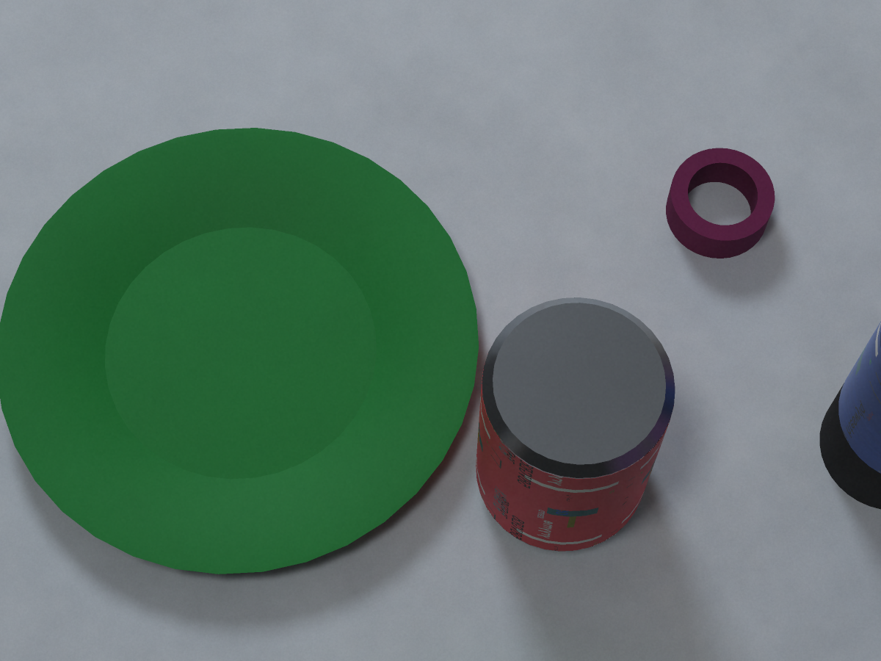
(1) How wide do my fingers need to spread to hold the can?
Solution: Roughly 2.8 in
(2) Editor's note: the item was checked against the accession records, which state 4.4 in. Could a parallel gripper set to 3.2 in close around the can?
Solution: Nope
